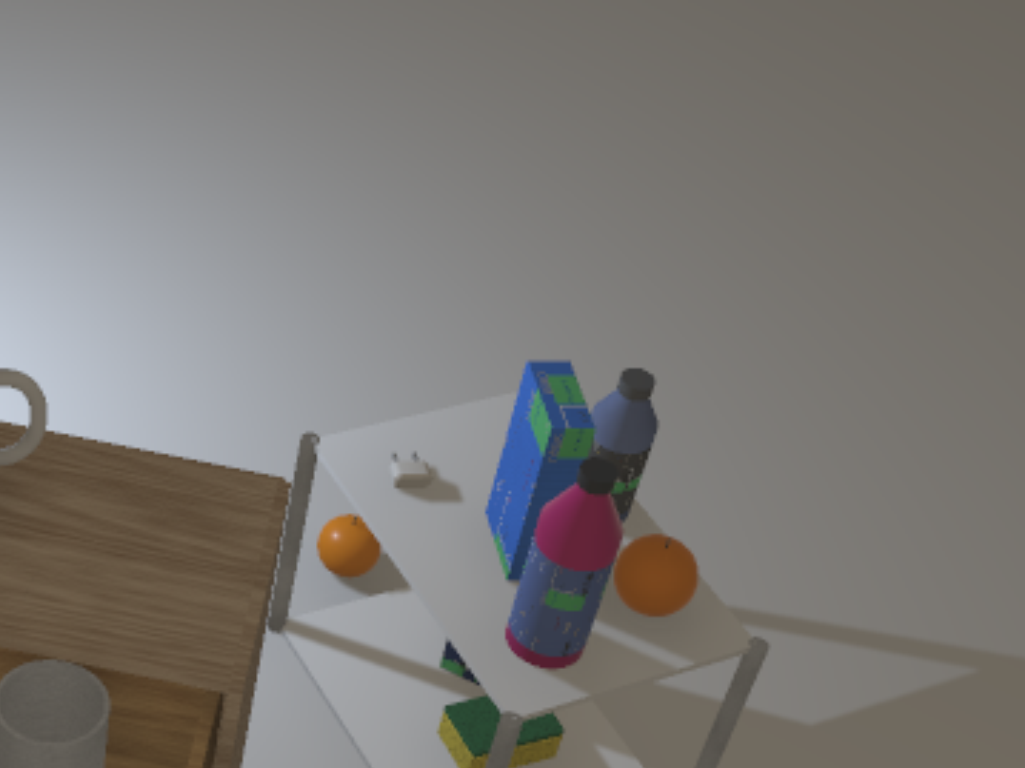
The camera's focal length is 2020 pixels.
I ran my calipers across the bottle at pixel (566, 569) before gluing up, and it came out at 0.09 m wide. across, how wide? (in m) 0.09 m
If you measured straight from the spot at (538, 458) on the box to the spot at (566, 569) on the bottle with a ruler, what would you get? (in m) around 0.15 m
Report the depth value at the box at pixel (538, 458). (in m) around 2.2 m
